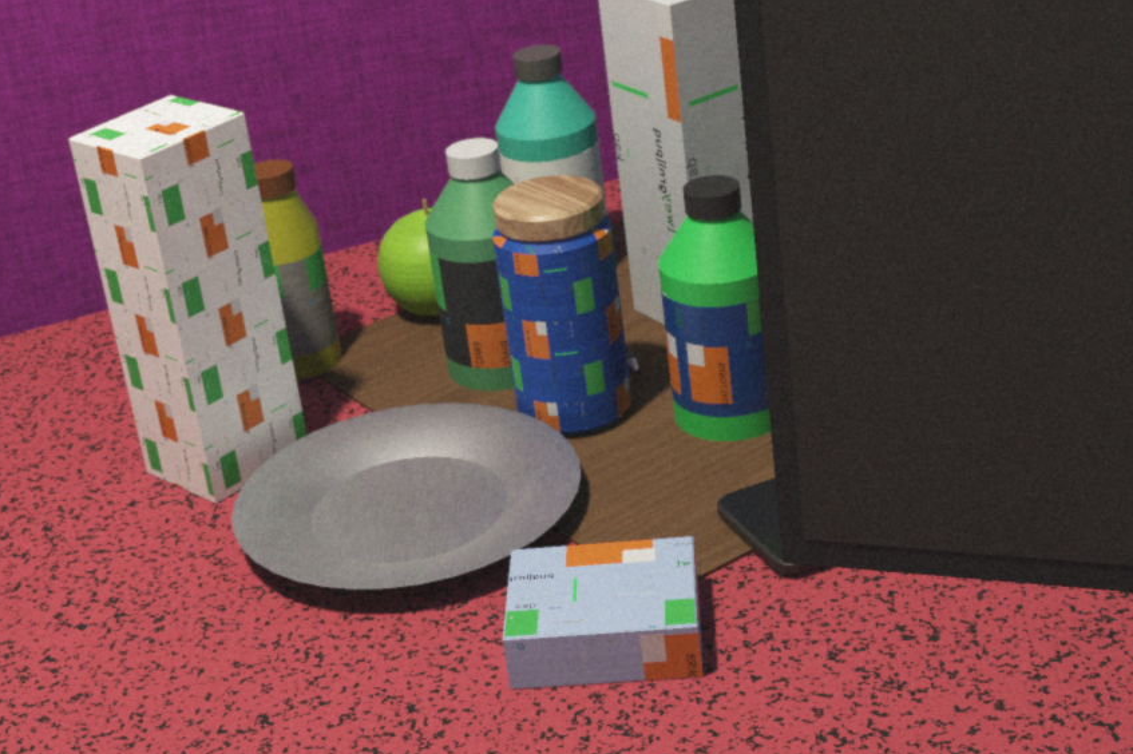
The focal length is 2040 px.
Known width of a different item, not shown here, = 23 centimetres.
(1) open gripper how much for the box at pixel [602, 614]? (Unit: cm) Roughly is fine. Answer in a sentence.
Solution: It measures about 9 centimetres.
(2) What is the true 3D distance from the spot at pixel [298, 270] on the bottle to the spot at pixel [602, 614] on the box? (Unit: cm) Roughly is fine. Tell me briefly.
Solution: About 37 centimetres apart.
